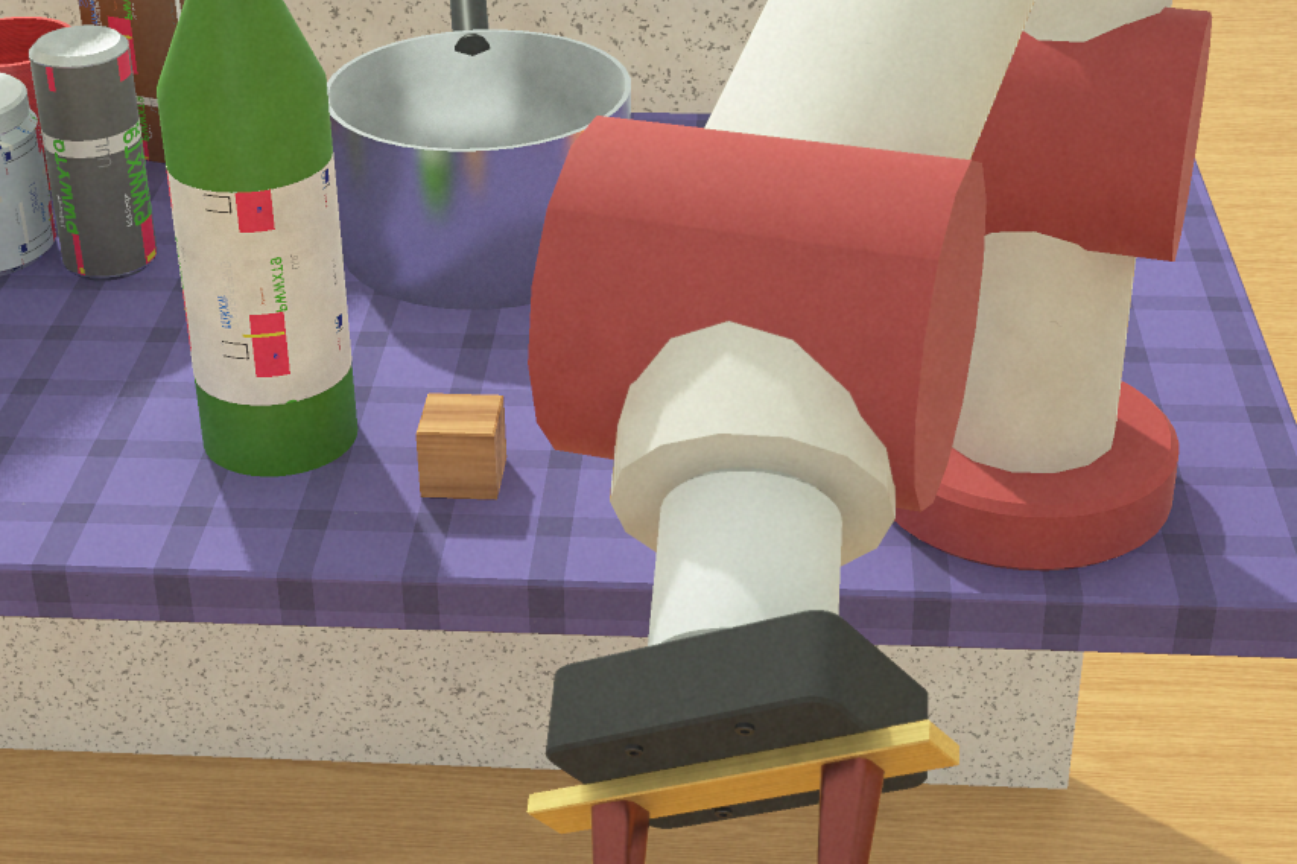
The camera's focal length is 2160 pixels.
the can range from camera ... 45.9 in
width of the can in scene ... 2.1 in
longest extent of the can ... 5.5 in
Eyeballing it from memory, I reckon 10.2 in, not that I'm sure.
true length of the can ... 5.5 in
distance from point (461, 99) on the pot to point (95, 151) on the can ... 9 in
